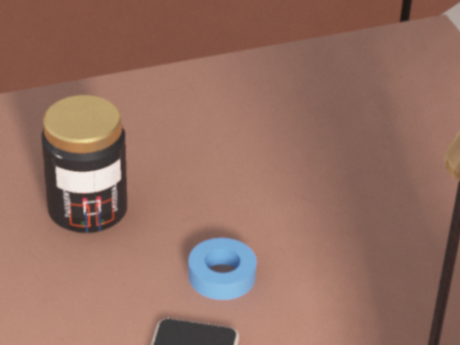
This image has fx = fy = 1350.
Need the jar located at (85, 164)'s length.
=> 12.3 cm
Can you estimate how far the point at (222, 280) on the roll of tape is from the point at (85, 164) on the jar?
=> 15.8 cm
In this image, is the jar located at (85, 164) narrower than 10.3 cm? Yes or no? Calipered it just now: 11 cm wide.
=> no
